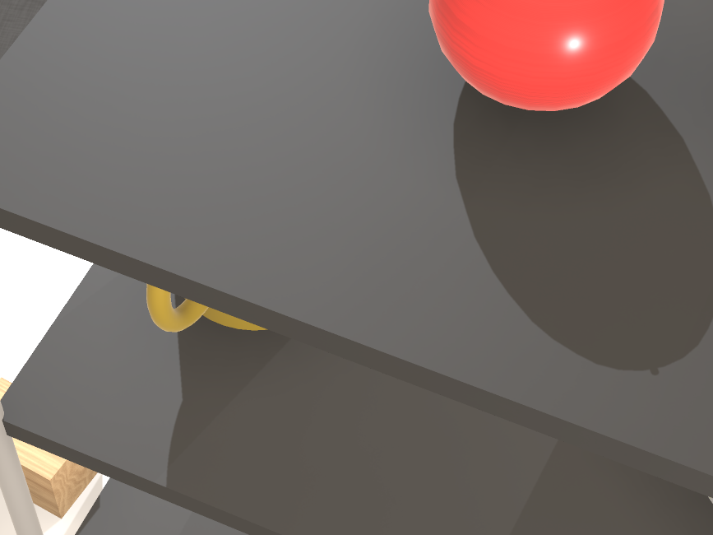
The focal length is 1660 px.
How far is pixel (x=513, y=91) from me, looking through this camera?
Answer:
573 mm
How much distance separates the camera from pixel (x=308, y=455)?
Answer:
707 mm
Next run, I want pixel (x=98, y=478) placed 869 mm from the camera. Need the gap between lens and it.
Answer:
900 mm
